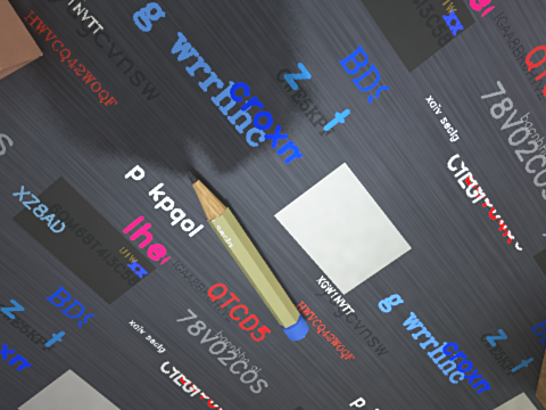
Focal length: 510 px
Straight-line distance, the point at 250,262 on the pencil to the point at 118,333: 0.073 meters.
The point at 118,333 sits 0.23 meters from the camera.
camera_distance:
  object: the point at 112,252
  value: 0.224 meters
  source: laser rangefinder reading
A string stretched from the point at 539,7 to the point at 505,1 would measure 0.014 meters.
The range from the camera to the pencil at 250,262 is 0.22 meters.
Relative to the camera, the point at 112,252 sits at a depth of 0.224 meters.
